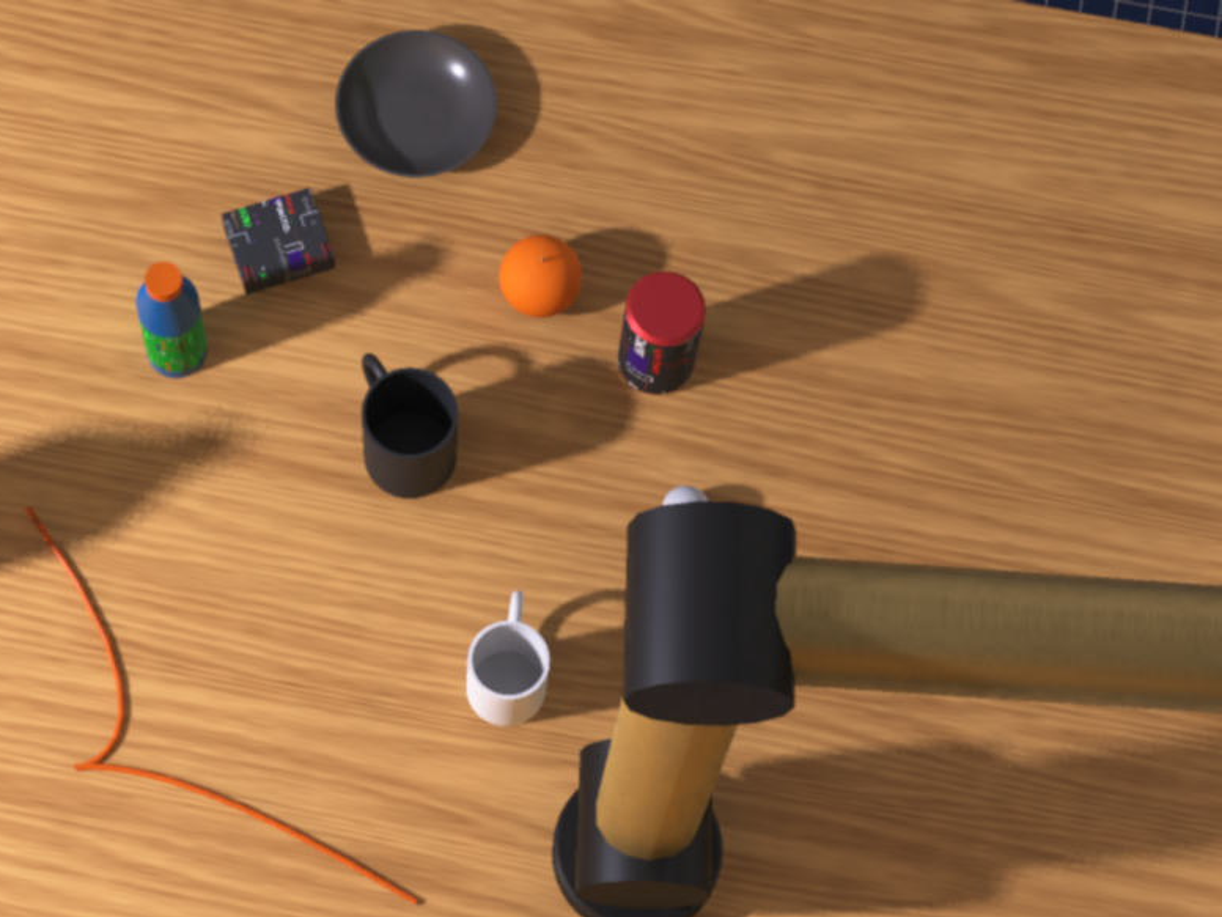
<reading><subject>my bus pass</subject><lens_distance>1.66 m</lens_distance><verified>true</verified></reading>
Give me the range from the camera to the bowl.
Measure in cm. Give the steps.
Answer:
Actual span ≈ 14.0 cm
Edge pixels: (335, 103), (496, 103)
Apparent span = 496 - 335 = 161 px
Focal length ≈ 3270 px
Distance from the camera = focal length * actual span / apparent span = 3270 * 14.0 / 161 = 284.3 cm
